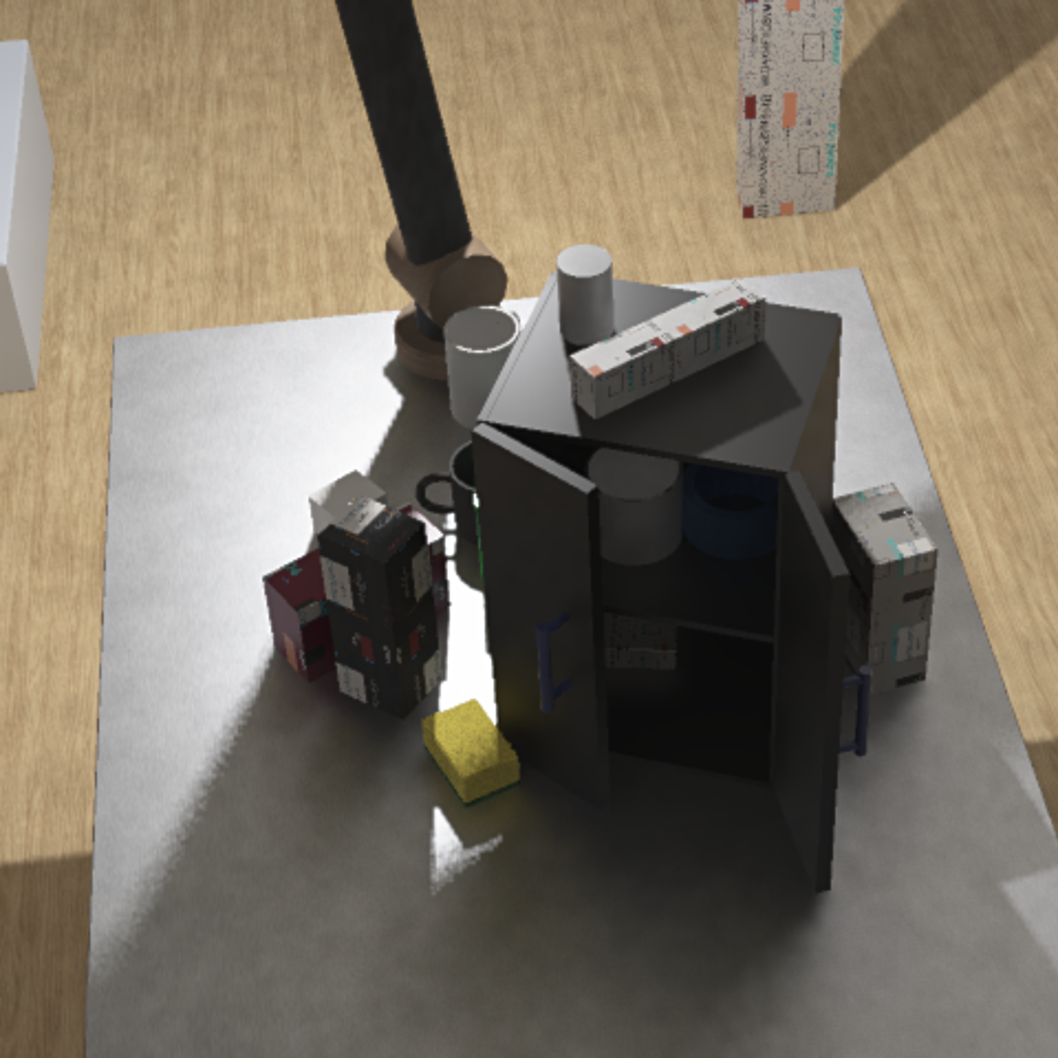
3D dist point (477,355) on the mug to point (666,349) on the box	1.8ft
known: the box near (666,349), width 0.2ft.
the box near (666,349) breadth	0.2ft
